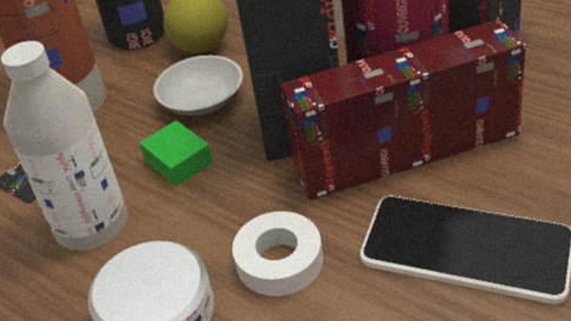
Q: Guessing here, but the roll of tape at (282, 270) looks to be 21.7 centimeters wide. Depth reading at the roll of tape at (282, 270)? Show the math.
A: Real size ≈ 6.3 cm
Opposite edges: (236, 264), (320, 243)
Size in pixels = √((320 − 236)² + (264 − 243)²) = 87 px
Focal length ≈ 790 px
Distance = focal length × real size / size in pixels = 790 × 6.3 / 87 = 57.2 cm
